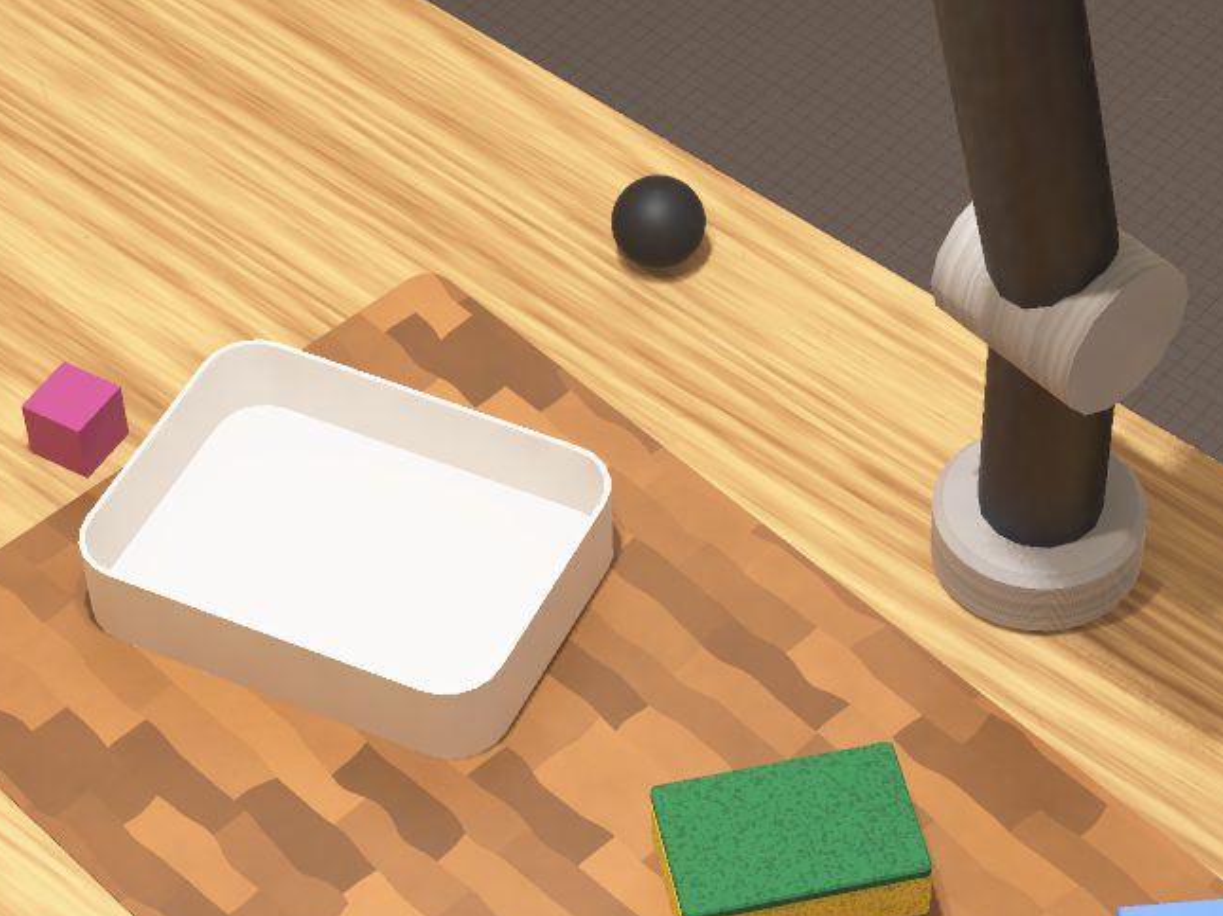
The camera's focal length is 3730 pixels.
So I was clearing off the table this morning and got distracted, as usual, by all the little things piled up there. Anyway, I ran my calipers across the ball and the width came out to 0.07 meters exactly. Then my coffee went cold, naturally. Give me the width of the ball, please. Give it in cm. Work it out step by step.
True size = 7.0 cm, as given
Answer: 7.0 cm
